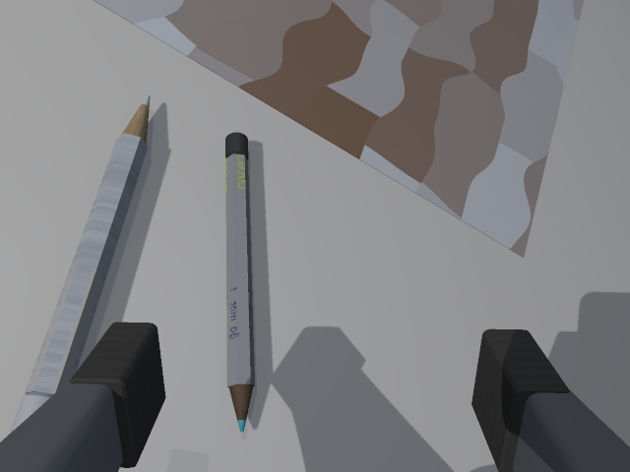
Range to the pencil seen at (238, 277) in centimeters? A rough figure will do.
The camera sees the pencil seen at (238, 277) at a depth of 17 centimetres.
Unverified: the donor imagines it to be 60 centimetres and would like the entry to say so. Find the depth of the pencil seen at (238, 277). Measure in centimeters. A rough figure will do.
Seen from the camera, the pencil seen at (238, 277) lies at a depth of 17 centimetres.
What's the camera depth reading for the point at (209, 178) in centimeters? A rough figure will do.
Relative to the camera, the point at (209, 178) sits at a depth of 19 centimetres.
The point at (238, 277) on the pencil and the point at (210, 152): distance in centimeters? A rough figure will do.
The point at (238, 277) on the pencil and the point at (210, 152) are 6 centimetres apart.
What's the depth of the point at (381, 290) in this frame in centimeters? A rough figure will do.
The camera is separated from the point at (381, 290) by 19 centimetres.
